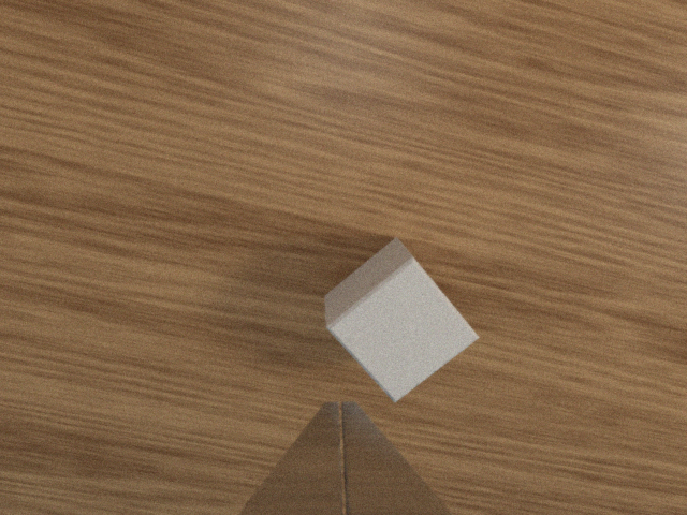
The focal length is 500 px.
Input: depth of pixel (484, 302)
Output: 21.7 cm
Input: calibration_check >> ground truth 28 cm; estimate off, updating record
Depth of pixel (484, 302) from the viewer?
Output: 28 cm
